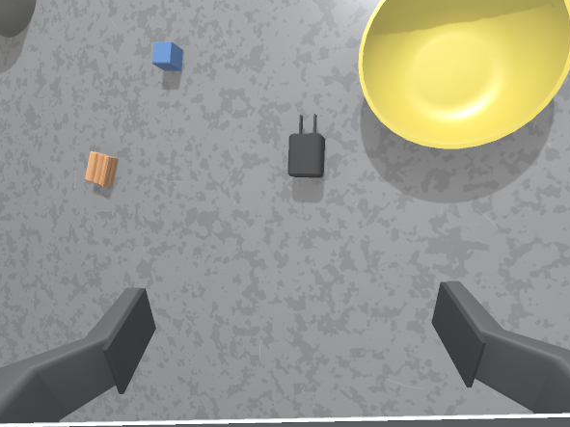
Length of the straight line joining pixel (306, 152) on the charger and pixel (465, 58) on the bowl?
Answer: The vector from pixel (306, 152) on the charger to pixel (465, 58) on the bowl has a length of 14.2 centimetres.
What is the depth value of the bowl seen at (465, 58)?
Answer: The depth at the bowl seen at (465, 58) is 25.1 centimetres.
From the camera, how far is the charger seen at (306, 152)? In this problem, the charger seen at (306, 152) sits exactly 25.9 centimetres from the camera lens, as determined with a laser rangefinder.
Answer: The charger seen at (306, 152) sits 25.9 centimetres from the camera.
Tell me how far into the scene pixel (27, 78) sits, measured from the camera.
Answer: Pixel (27, 78) sits 38.5 centimetres from the camera.
